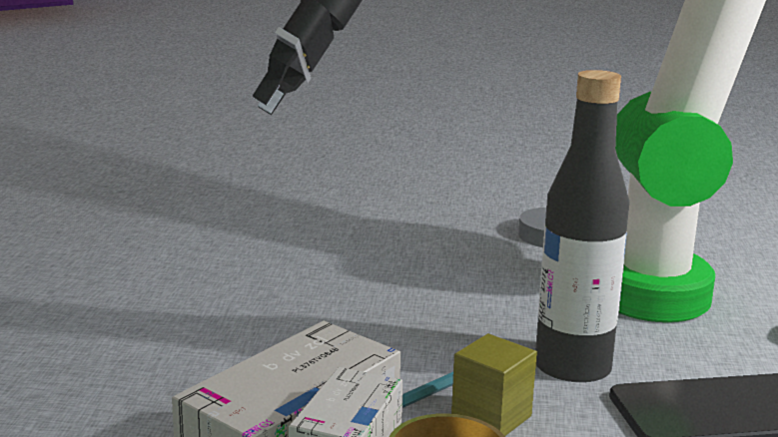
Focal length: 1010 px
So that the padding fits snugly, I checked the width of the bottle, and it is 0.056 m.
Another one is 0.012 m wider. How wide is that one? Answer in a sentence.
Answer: It works out to 0.068 m.
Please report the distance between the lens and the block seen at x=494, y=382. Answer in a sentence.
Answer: It's 0.658 m away.
